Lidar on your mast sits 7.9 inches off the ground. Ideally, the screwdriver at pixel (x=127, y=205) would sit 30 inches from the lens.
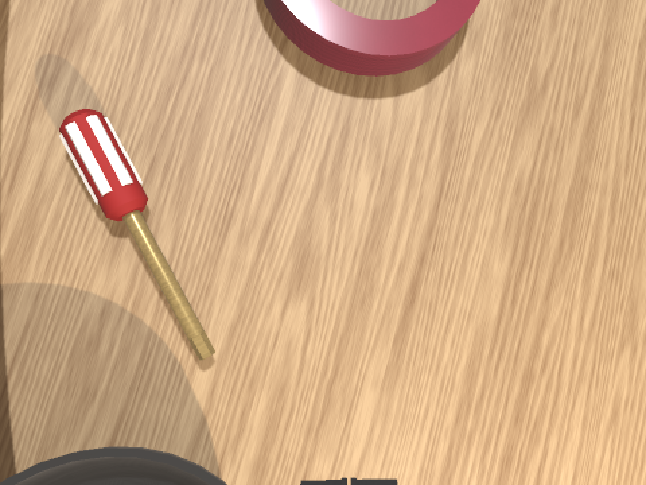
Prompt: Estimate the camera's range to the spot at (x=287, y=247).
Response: About 9.8 inches.

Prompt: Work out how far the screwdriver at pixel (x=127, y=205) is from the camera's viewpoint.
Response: About 8.8 inches.

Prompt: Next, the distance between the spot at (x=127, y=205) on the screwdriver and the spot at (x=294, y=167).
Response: About 2.9 inches.

